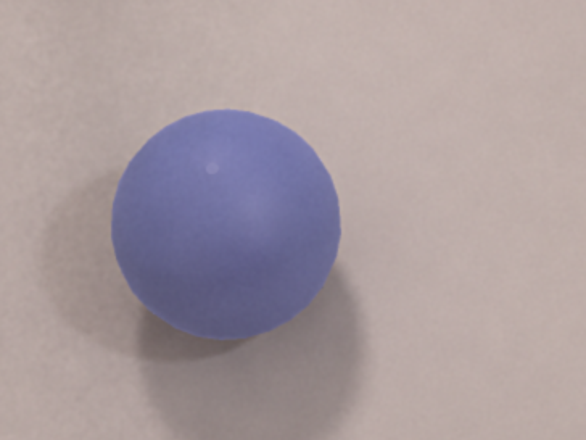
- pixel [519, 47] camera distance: 509 millimeters
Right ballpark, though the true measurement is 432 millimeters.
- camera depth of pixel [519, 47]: 432 millimeters
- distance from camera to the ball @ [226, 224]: 354 millimeters
